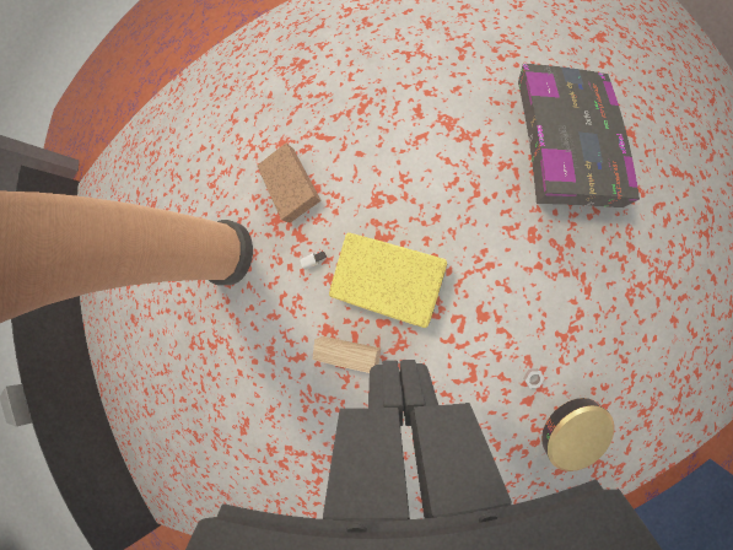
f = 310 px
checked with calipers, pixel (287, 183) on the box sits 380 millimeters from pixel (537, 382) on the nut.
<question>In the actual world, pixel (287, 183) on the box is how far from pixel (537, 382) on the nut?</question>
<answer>380 millimeters.</answer>
